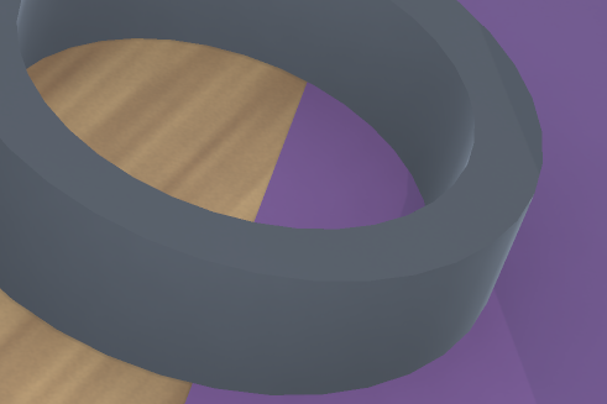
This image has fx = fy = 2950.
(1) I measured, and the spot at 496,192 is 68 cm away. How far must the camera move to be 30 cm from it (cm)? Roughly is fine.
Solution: 38 cm
